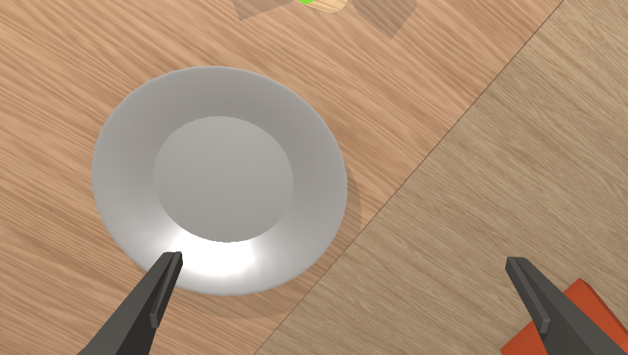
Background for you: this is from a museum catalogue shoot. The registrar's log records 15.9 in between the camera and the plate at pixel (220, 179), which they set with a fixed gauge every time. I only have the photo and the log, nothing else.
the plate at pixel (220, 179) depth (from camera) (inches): 15.9
